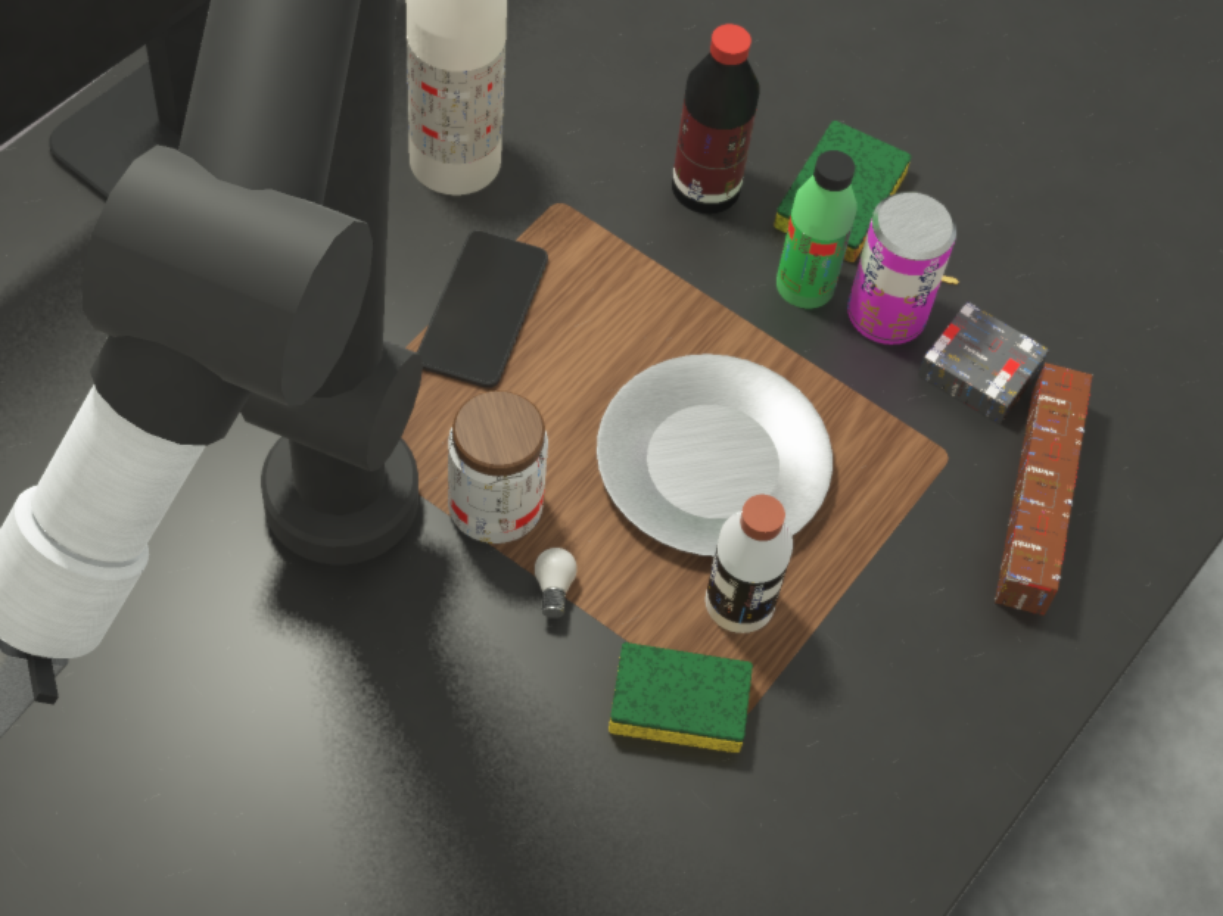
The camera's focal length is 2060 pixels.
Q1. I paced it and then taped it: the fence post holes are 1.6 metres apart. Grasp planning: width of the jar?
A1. 0.07 metres

